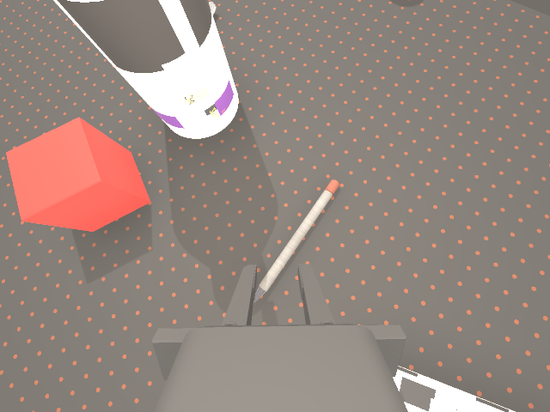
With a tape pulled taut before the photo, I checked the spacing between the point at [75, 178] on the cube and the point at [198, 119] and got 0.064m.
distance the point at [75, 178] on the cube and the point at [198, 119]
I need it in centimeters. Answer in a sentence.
The vector from the point at [75, 178] on the cube to the point at [198, 119] has a length of 6.4 centimeters.

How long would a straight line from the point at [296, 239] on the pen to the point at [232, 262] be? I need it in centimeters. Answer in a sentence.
The segment joining the point at [296, 239] on the pen and the point at [232, 262] has a length of 3.7 centimeters.

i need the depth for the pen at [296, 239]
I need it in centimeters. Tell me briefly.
The pen at [296, 239] sits 12 centimeters from the camera.

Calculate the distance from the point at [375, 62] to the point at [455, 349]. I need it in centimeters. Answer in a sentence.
A straight line from the point at [375, 62] to the point at [455, 349] would be 16.9 centimeters long.

